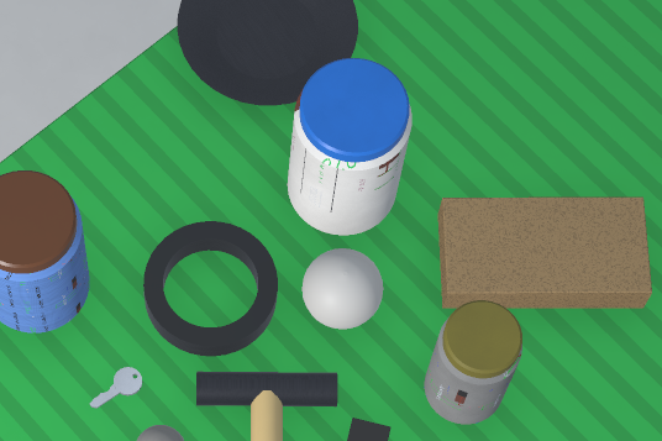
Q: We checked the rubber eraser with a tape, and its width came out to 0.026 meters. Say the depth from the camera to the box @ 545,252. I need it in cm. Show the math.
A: True size ≈ 8.8 cm
Opposite edges: (544, 198), (545, 308)
Size in pixels = √((545 - 544)² + (308 - 198)²) = 110 px
Focal length ≈ 1990 px
Depth = focal length · true size / size in pixels = 1990 · 8.8 / 110 = 159.2 cm
